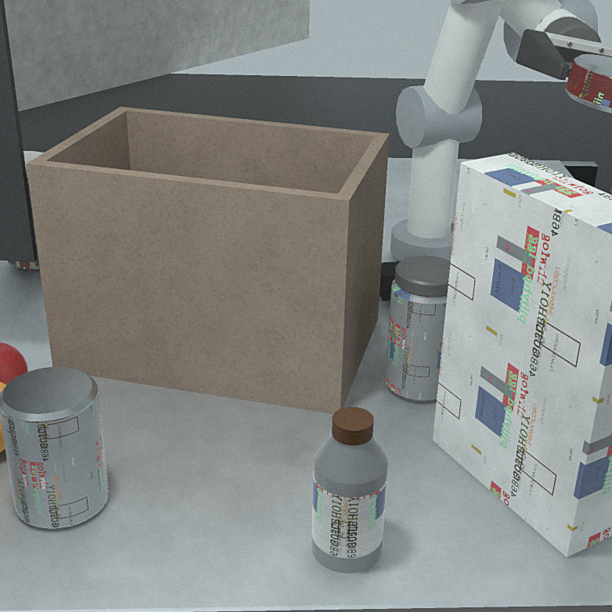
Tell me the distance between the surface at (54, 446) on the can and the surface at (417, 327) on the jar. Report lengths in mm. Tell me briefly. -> Estimated: 346 millimeters.
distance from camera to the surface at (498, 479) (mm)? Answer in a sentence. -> It's 761 millimeters away.
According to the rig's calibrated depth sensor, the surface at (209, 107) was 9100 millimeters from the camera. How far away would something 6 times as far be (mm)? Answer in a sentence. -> That comes to 54600 millimeters.
